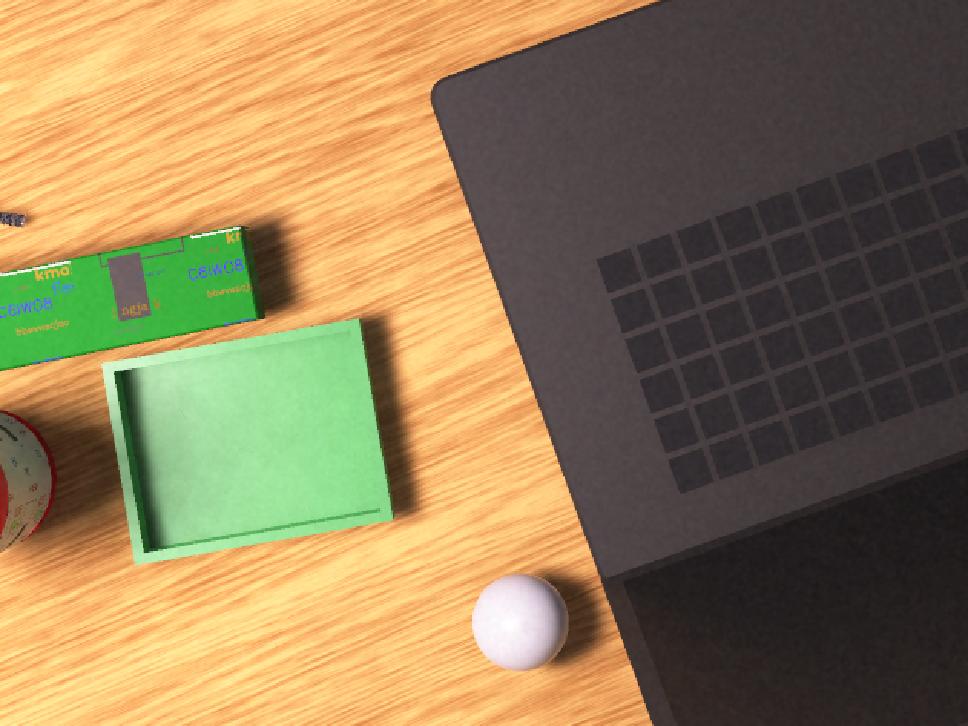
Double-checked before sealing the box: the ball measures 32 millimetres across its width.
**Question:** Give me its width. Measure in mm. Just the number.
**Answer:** 32

